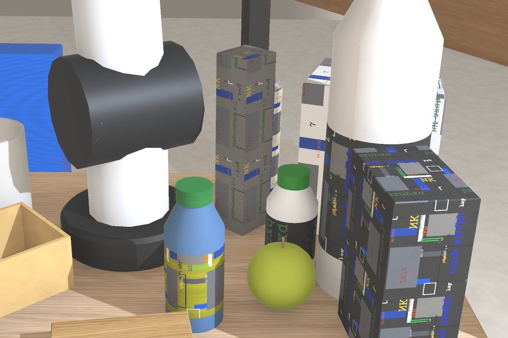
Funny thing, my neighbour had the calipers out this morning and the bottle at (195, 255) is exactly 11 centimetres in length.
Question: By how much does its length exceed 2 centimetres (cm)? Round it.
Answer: 9 centimetres

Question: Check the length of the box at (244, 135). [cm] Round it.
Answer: 16 centimetres

